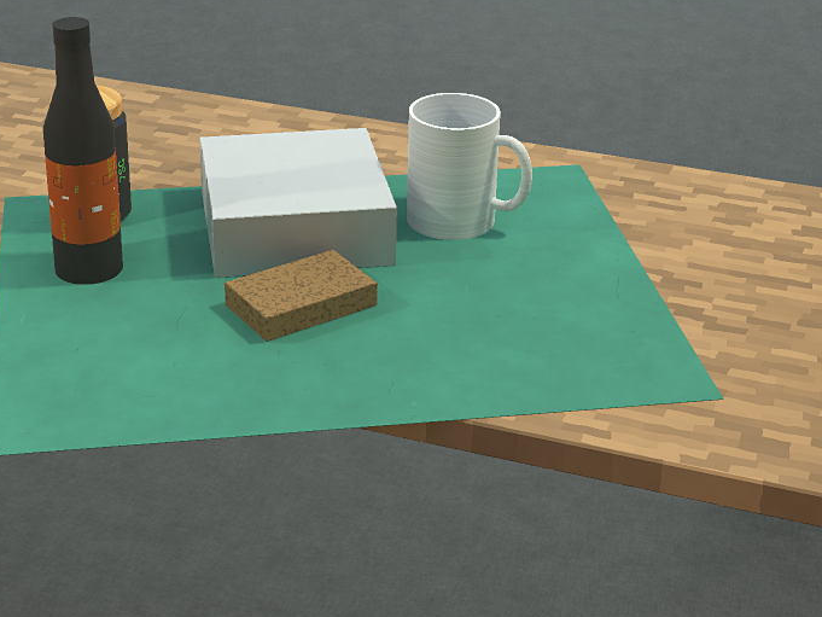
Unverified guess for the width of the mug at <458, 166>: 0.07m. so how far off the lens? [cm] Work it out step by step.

Actual size ~ 11.2 cm
Edge pixels: (408, 166), (531, 166)
Size in the image = 531 - 408 = 123 px
Focal length ~ 1630 px
Depth = focal length * actual size / size in the image = 1630 * 11.2 / 123 = 148.4 cm
